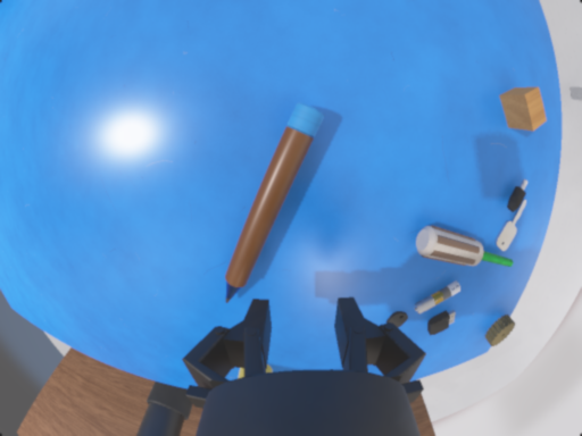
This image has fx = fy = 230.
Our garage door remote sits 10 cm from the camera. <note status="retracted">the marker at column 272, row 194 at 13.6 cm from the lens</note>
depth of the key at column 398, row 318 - 16.8 cm.
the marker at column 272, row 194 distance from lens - 11.7 cm.
